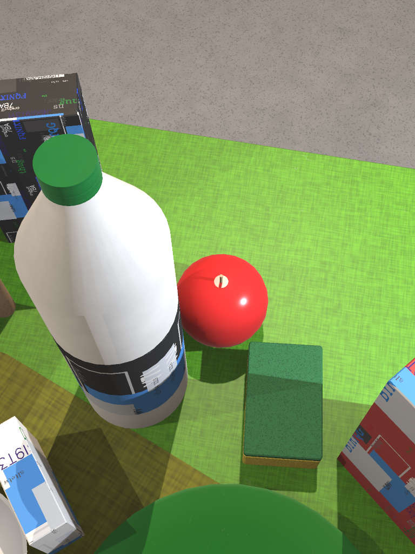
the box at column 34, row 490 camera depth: 49 centimeters.
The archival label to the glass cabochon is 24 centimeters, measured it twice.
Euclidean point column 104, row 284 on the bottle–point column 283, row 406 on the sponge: 24 centimeters.
